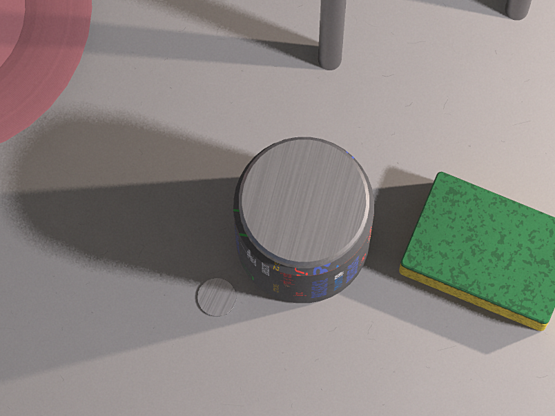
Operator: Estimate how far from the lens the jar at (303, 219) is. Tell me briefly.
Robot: Estimated at 2.25 m.
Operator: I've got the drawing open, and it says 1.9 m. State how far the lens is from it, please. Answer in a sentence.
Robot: That's 1.9 m.
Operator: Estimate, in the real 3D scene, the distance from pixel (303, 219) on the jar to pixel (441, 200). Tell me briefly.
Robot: Straight line: 0.12 m.
